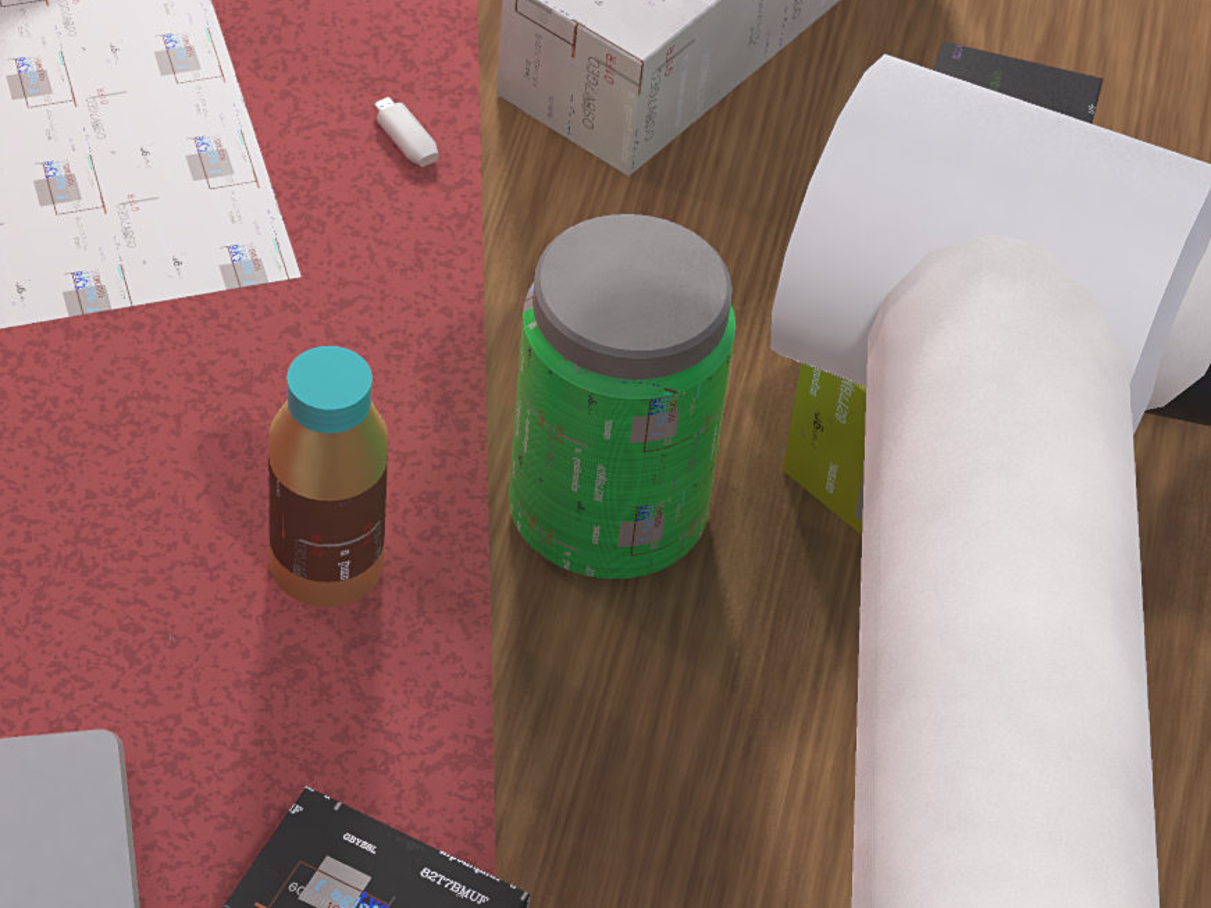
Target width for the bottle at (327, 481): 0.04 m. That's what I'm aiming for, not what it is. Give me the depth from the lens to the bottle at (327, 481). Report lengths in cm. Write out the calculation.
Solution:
True size ≈ 4.2 cm
Opposite edges: (269, 476), (385, 476)
Apparent size = 385 − 269 = 116 px
Focal length ≈ 3430 px
Depth = focal length × true size ÷ apparent size = 3430 × 4.2 ÷ 116 = 124.2 cm
